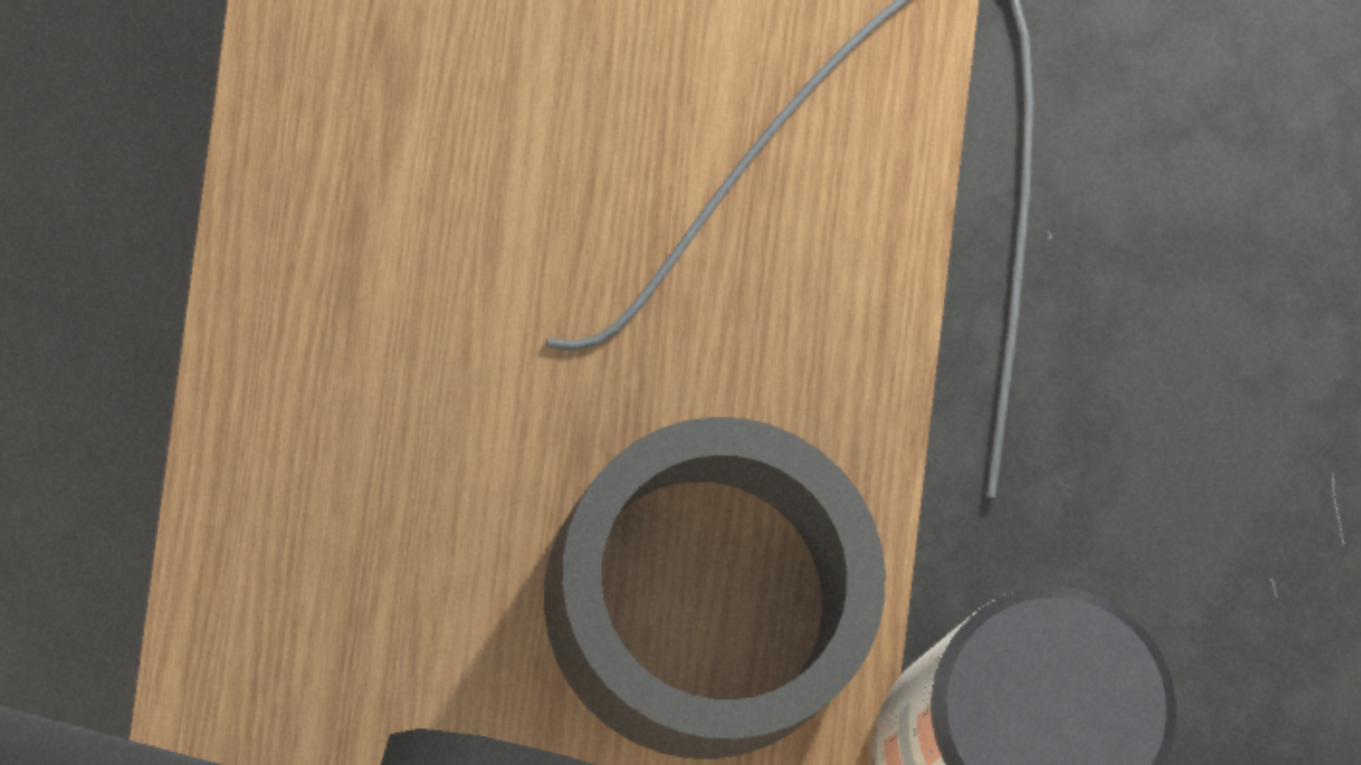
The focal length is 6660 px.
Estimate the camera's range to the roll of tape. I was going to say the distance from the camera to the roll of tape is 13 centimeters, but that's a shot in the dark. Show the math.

Physical size ≈ 10.6 cm
Endpoints: (591, 710), (836, 465)
Apparent size = √((836 - 591)² + (710 - 465)²) = 346 px
Distance = focal length · physical size / apparent size = 6660 · 10.6 / 346 = 204.0 cm
